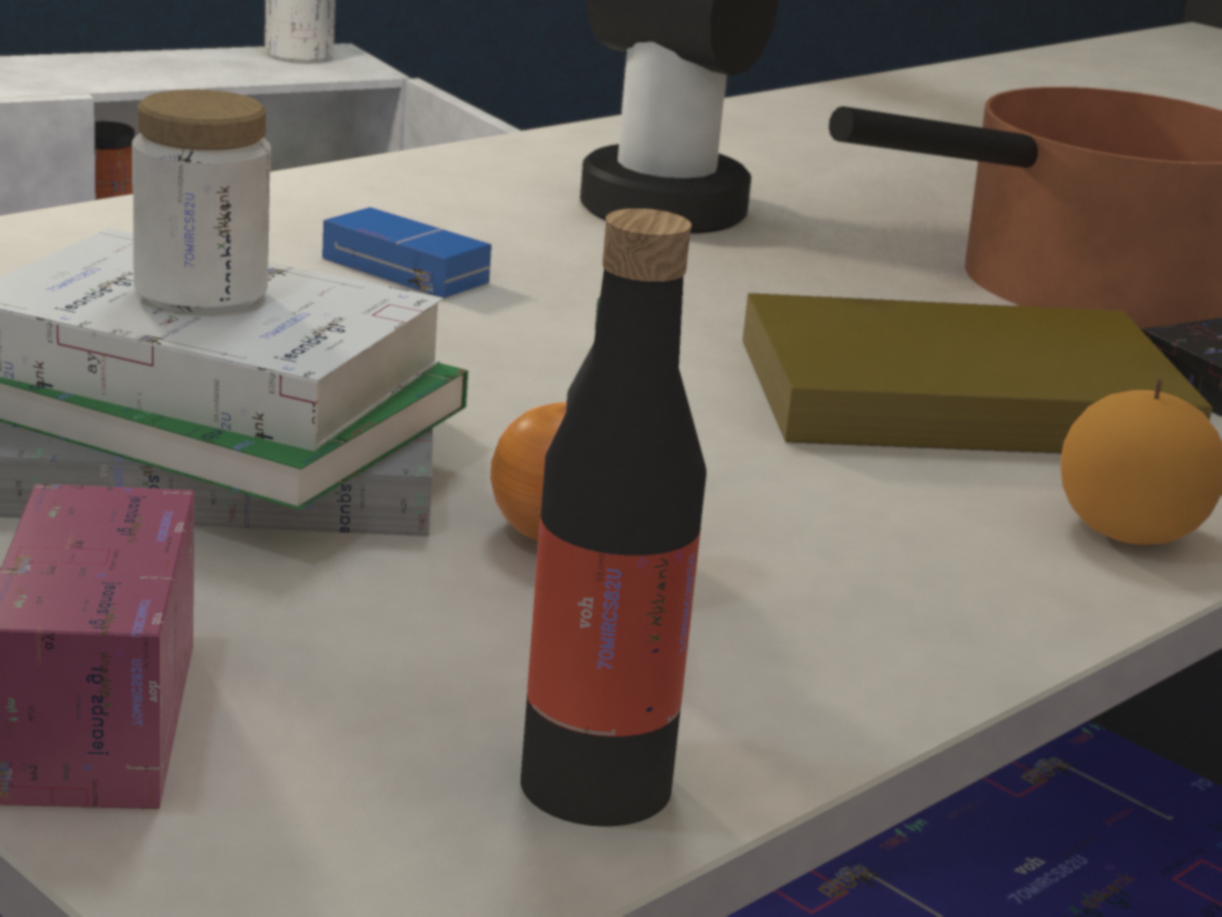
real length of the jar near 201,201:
109 millimetres
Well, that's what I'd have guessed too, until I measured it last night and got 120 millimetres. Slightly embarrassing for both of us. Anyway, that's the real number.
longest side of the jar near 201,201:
120 millimetres
